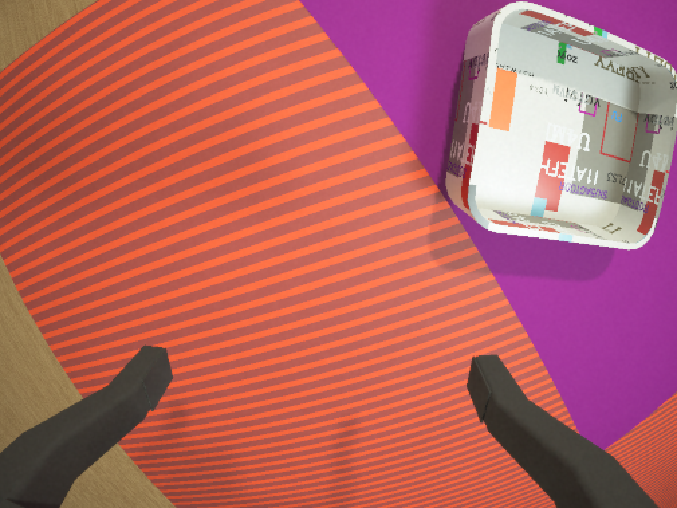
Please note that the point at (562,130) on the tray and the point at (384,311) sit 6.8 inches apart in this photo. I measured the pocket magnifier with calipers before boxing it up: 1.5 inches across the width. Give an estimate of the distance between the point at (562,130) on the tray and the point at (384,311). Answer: 6.8 inches
